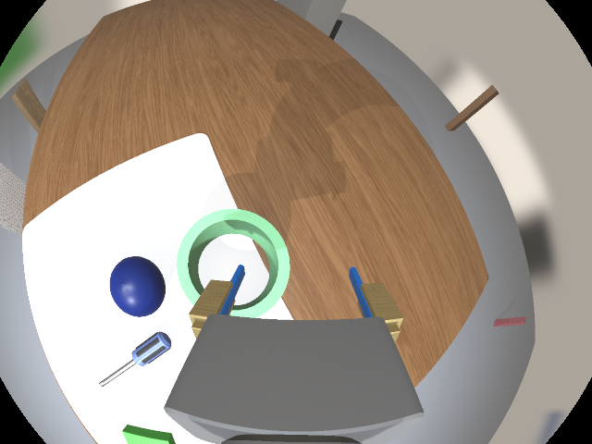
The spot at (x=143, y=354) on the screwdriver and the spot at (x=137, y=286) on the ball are 8 cm apart.
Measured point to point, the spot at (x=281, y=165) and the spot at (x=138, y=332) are 26 cm apart.
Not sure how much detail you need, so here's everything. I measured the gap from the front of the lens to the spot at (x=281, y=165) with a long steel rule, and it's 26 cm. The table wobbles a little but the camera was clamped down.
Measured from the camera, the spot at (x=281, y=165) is 26 cm away.
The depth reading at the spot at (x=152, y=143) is 22 cm.
